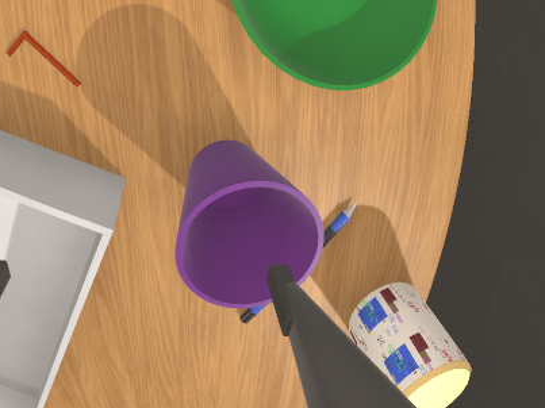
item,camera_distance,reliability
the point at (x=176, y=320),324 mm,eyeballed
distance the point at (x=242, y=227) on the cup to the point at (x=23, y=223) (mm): 158
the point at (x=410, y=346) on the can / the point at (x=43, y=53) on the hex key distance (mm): 332
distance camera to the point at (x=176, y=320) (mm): 322
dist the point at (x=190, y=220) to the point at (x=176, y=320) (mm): 177
